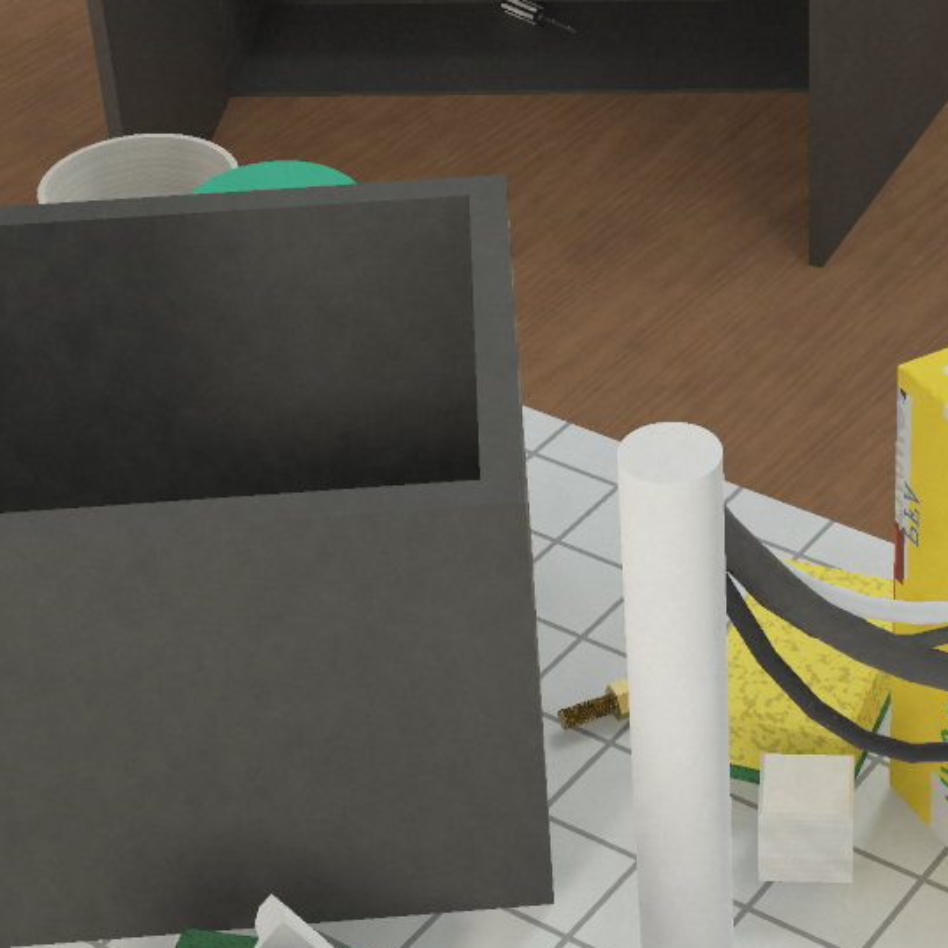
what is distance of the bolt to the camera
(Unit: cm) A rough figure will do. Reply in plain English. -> The bolt sits about 101 cm away.
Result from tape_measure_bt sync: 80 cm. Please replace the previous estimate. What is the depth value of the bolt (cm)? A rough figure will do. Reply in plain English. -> According to the information above, 80 cm.
